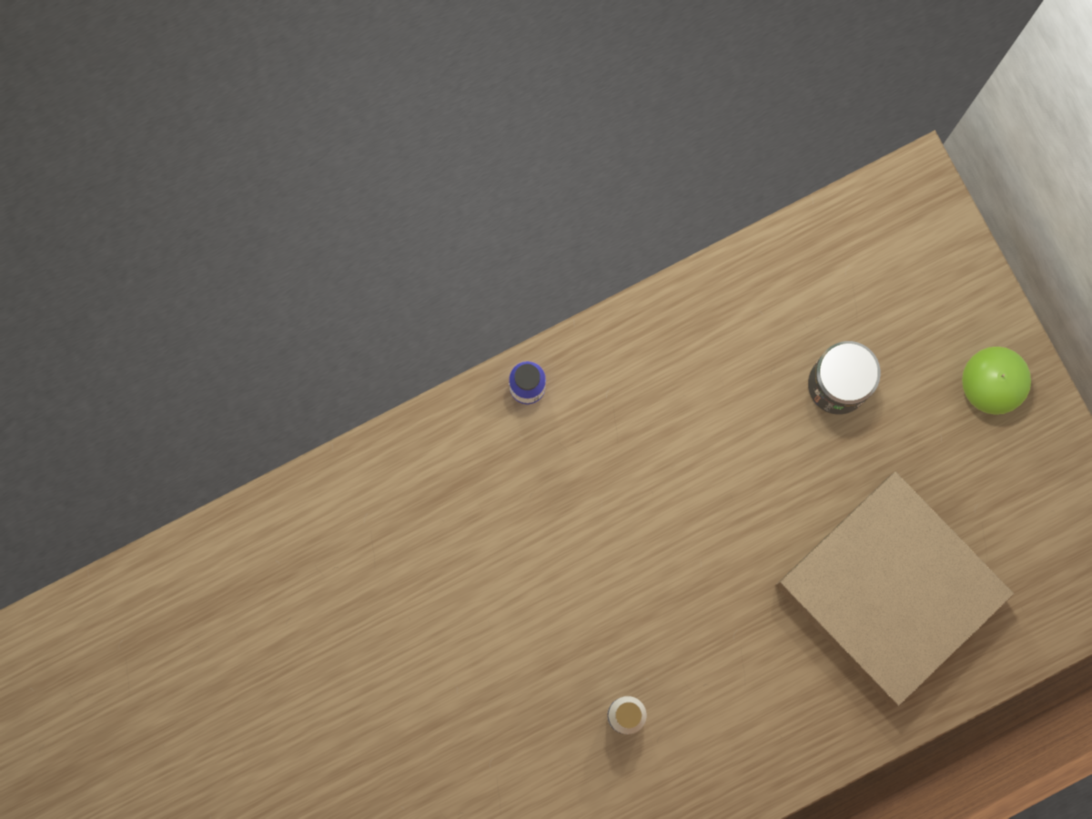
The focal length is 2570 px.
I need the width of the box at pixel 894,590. Around 20 centimetres across.
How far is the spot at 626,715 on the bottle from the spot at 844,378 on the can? It comes to 47 centimetres.
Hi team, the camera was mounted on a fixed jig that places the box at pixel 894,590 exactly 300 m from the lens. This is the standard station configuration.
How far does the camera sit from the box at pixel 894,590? It looks closer to 300 centimetres, so I'd double-check that 300 m.
